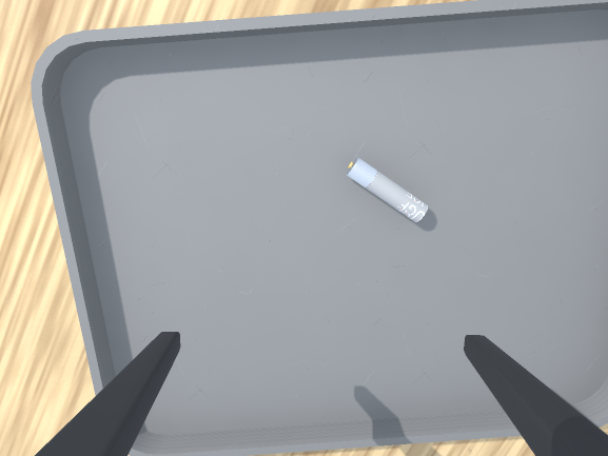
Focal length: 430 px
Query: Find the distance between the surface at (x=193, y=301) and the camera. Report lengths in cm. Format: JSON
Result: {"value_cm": 23.9}
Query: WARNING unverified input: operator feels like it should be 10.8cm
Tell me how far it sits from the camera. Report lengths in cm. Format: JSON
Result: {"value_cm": 23.9}
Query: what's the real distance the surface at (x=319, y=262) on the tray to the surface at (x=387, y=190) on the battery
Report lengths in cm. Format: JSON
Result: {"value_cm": 5.3}
